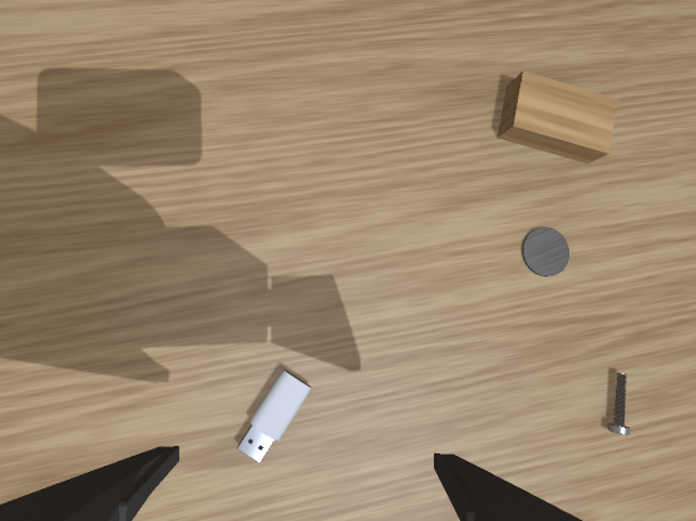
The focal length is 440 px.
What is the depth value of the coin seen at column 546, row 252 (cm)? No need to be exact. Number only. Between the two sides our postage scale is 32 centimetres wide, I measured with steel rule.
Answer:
23
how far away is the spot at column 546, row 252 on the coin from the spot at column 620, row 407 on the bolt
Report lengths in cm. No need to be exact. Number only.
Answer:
8
